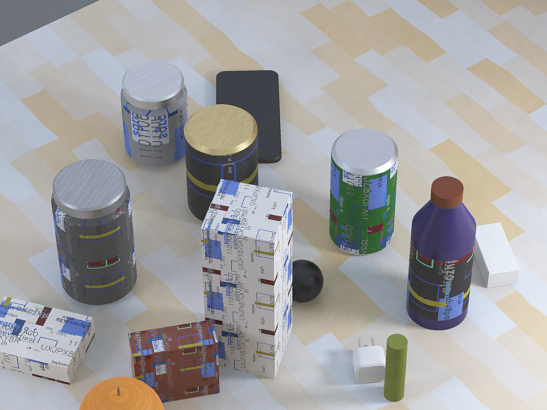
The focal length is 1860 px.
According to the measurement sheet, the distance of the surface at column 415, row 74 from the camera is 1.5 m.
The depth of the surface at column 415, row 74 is 1.5 m.
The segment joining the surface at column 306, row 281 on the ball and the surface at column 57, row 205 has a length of 0.2 m.
